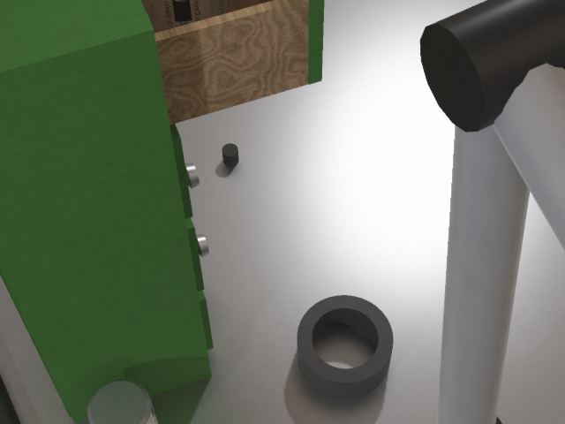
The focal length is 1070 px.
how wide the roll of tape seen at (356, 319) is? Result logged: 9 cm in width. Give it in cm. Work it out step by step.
Real size = 9.0 cm (given)
Answer: 9.0 cm
